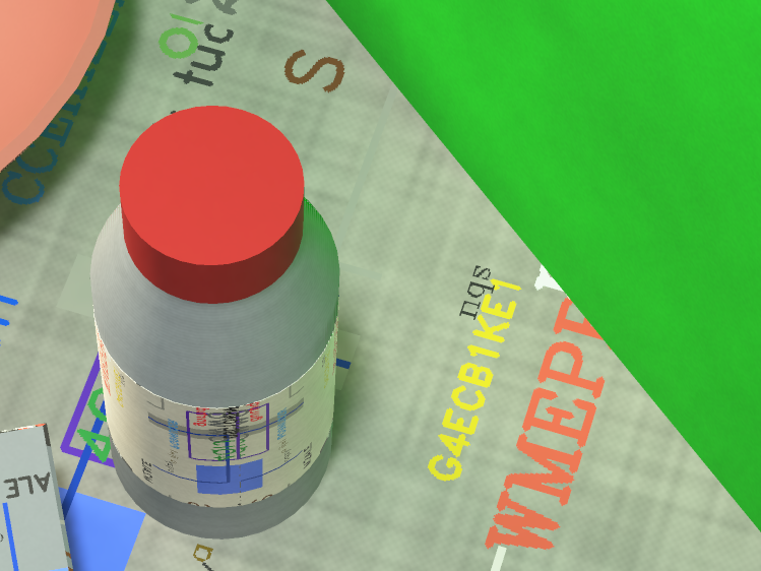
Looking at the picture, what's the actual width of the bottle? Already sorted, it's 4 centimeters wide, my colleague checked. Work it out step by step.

True size = 4.0 cm (from the question)
Answer: 4.0 cm
